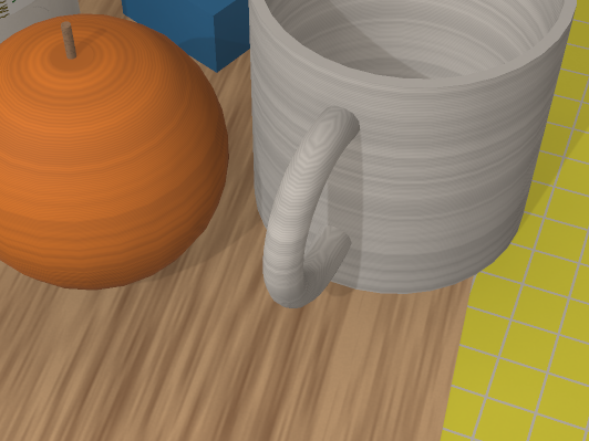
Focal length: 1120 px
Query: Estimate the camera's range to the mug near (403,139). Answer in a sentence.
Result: The mug near (403,139) is at a depth of 27 cm.
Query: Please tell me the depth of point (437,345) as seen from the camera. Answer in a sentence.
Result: Relative to the camera, point (437,345) sits at a depth of 31 cm.
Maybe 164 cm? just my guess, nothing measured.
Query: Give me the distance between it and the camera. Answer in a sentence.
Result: Point (437,345) has a depth from the camera of 31 cm.
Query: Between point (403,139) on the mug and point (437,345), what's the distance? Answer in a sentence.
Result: Measured in 3D, the distance from point (403,139) on the mug to point (437,345) is 7 cm.
